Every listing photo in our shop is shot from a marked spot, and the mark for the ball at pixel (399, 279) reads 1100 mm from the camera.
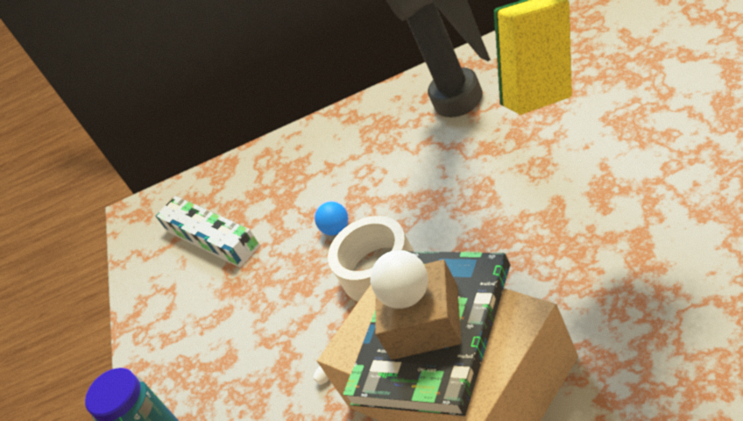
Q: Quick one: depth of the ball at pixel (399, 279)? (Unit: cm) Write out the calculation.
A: Depth = 110.0 cm (from the question)
Answer: 110.0 cm
